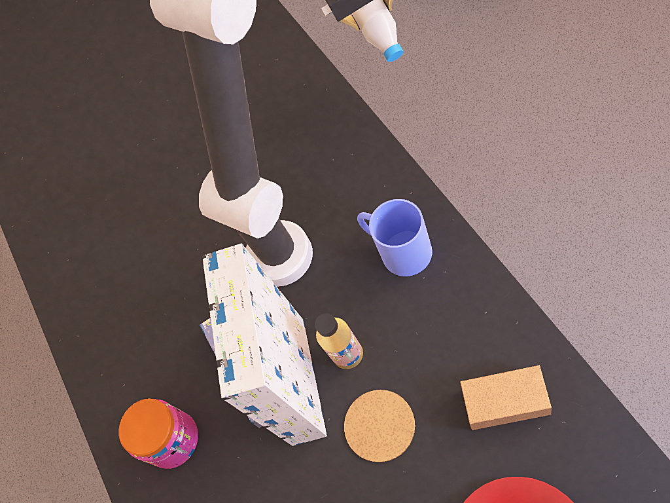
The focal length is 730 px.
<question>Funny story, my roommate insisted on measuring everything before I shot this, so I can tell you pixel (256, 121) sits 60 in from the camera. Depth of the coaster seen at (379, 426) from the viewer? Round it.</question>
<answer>That's 47 in.</answer>
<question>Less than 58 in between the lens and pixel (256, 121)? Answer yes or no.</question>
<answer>No.</answer>
